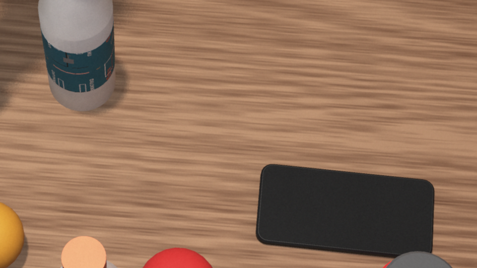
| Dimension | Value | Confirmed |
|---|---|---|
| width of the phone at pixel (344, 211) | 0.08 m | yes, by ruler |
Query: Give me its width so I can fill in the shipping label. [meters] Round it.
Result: 0.08 m
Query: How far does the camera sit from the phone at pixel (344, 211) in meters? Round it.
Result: roughly 1.22 m
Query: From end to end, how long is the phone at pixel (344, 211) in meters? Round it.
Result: roughly 0.16 m
